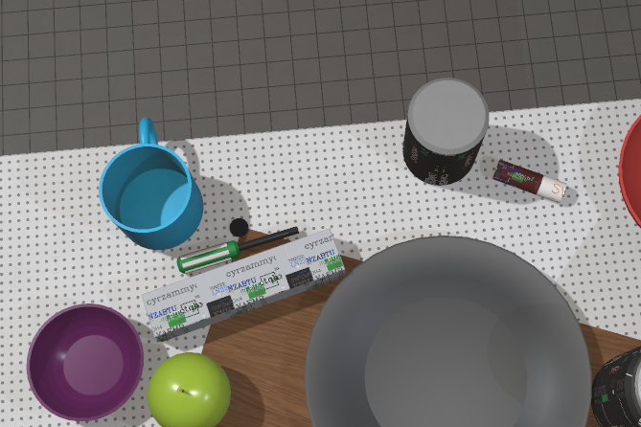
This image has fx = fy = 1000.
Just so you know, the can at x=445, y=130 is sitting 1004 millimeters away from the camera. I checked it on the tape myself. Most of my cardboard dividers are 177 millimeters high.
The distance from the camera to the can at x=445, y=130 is 1004 millimeters.
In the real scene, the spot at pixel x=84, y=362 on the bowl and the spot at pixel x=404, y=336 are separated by 342 millimeters, point to point.
